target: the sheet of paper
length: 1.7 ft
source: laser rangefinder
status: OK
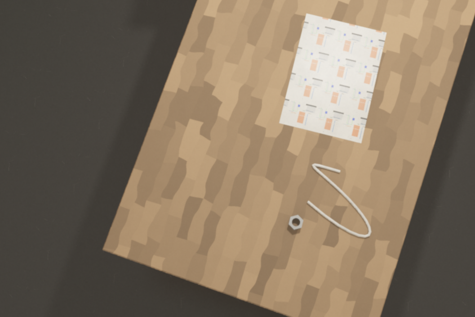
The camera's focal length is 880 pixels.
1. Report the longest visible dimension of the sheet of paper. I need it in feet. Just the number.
1.7
